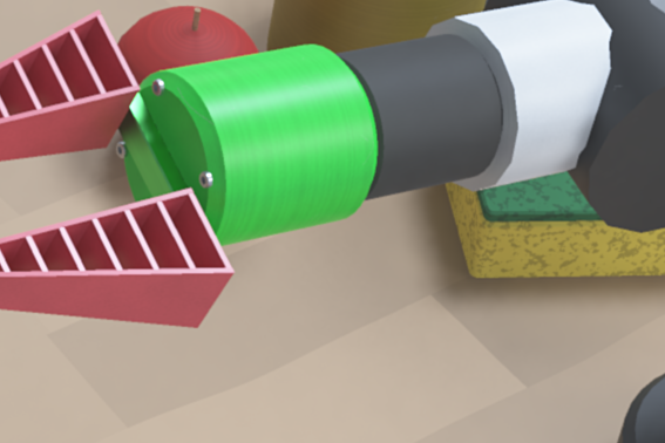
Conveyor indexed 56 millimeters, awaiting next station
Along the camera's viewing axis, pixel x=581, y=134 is 1003 millimeters out.
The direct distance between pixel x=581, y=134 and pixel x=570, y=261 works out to 266 millimeters.
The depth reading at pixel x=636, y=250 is 1266 millimeters.
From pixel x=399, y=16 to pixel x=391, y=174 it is 319 millimeters.
